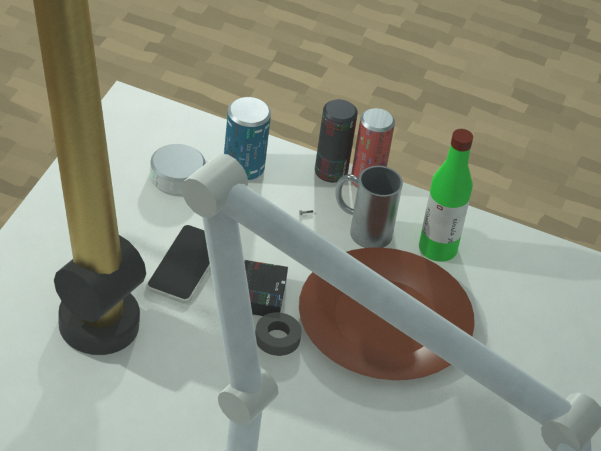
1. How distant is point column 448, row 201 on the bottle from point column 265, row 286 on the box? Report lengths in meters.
0.29
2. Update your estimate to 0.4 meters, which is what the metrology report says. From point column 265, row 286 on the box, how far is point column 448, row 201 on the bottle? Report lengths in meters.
0.4
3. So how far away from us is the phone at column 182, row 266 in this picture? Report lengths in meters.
3.54
